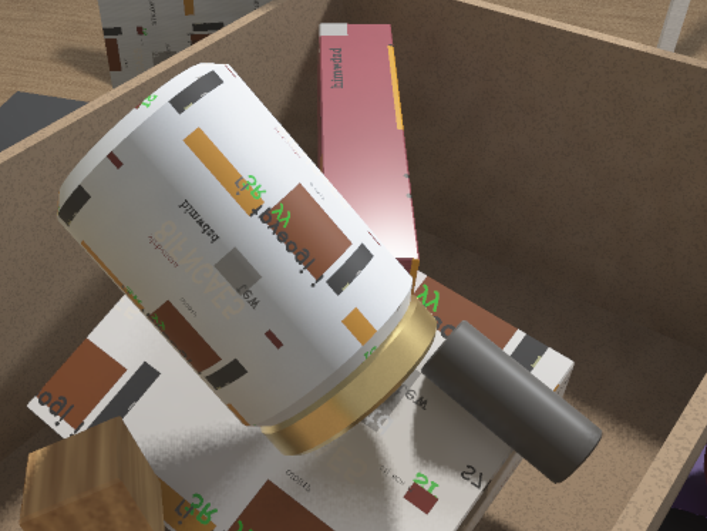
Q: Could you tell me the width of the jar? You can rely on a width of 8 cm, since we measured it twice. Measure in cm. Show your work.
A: True size ≈ 8.0 cm (your figure)
No estimate is needed, so the answer is 8.0 cm.
